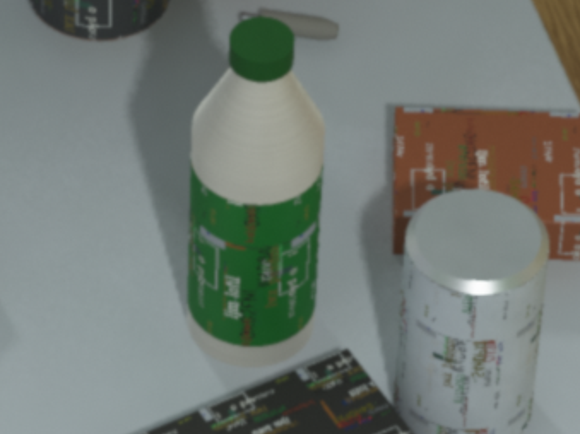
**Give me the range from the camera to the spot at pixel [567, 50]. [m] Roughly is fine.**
3.5

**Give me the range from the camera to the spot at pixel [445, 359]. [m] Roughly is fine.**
2.2

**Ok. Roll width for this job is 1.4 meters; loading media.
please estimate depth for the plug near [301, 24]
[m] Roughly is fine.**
2.4

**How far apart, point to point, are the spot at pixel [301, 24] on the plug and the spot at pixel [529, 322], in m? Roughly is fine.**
0.3

